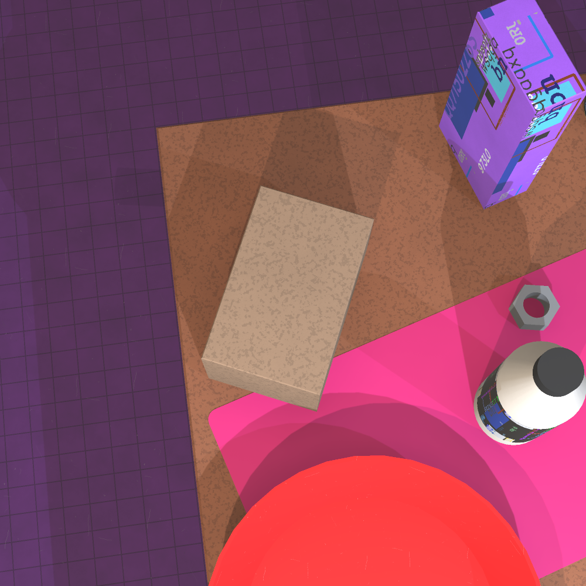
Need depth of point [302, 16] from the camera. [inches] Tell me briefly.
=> Depth: 68.9 inches.
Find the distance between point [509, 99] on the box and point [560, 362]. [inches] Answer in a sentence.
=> My estimate is 7.2 inches.
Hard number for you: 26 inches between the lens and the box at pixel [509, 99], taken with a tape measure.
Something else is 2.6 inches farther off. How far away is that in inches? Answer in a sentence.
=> That would be 28.6 inches.
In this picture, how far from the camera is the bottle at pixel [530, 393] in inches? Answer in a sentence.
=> The camera is 25.1 inches from the bottle at pixel [530, 393].
